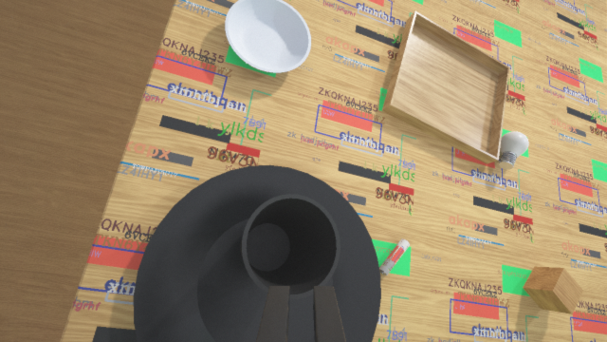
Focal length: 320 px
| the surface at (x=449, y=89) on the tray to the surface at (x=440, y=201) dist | 15.5 centimetres |
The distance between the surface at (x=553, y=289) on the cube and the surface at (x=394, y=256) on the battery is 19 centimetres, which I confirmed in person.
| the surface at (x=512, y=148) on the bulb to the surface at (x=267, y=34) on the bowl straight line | 33 centimetres |
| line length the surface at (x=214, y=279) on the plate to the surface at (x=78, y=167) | 85.4 centimetres |
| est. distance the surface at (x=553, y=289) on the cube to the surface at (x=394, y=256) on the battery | 19 centimetres |
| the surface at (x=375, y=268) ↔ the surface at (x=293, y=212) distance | 11.8 centimetres |
